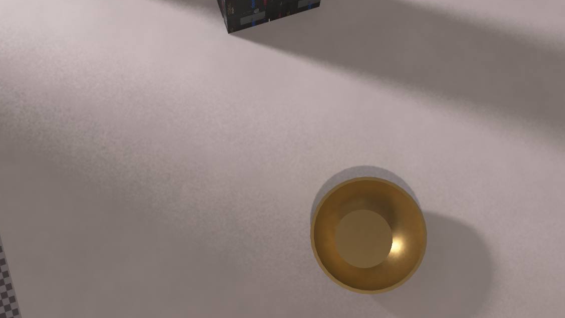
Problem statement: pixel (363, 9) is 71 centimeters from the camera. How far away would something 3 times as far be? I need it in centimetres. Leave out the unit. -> 213
